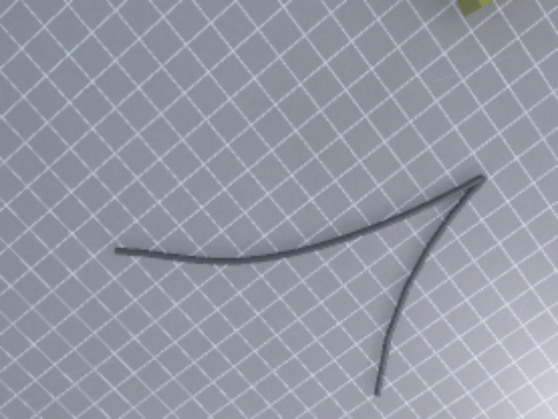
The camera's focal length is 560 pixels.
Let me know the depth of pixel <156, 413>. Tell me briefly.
The range from the camera to pixel <156, 413> is 315 millimeters.
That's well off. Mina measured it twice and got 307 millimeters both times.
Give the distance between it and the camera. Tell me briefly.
Measured from the camera, pixel <156, 413> is 307 millimeters away.
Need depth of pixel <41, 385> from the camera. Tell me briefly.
Relative to the camera, pixel <41, 385> sits at a depth of 311 millimeters.
